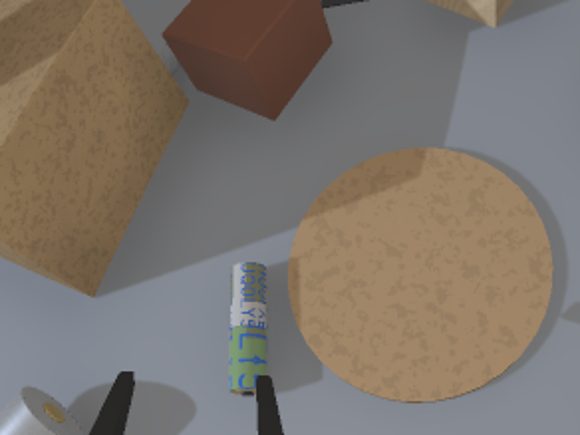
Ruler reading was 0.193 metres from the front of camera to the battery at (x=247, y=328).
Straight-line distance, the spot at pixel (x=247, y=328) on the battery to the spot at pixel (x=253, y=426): 0.037 metres.
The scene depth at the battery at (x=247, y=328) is 0.193 metres.
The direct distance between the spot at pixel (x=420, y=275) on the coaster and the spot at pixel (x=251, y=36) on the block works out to 0.115 metres.
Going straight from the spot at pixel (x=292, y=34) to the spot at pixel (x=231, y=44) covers 0.03 metres.
